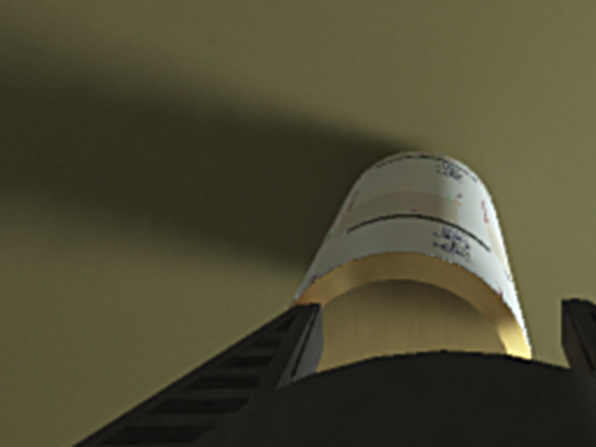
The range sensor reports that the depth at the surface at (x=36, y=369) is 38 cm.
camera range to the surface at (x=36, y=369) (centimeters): 38
